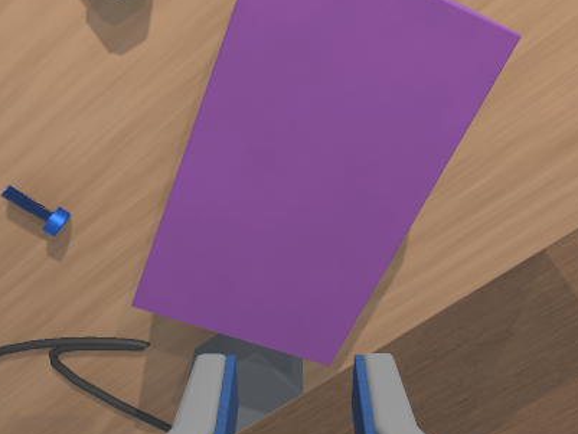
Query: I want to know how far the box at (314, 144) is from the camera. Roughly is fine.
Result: Approx. 21 cm.
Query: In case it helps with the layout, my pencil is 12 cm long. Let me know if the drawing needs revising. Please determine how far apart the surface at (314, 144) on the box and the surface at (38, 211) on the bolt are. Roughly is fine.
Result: Approx. 17 cm.
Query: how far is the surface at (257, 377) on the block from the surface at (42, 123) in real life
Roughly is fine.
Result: Approx. 18 cm.
